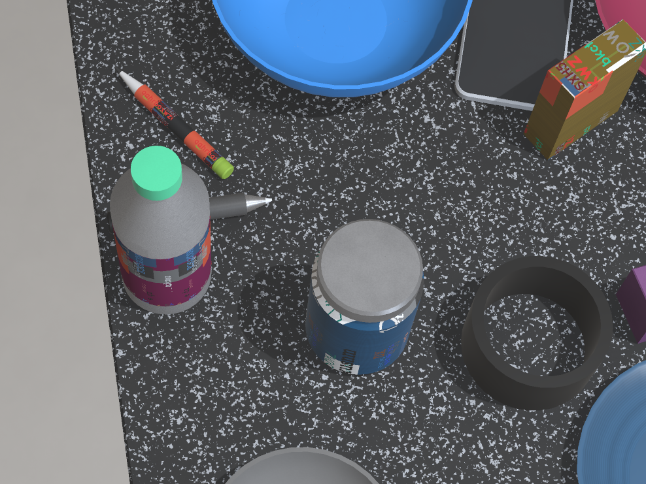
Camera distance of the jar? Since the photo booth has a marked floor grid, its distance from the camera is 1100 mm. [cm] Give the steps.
Depth ≈ 110.0 cm (given)
So the depth is 110.0 cm.
